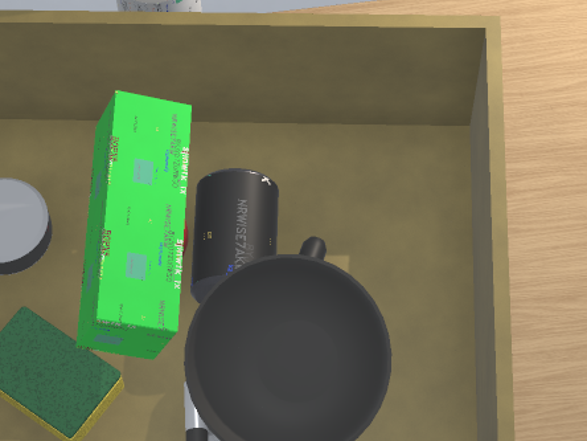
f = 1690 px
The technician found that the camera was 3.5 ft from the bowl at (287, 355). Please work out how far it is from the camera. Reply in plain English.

The camera is 3.5 ft from the bowl at (287, 355).

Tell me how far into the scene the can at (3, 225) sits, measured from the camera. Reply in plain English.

The depth is 3.8 ft.

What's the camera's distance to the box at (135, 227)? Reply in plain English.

It's 3.5 ft away.

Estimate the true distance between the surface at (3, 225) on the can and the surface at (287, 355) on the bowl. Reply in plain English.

Straight line: 0.8 ft.

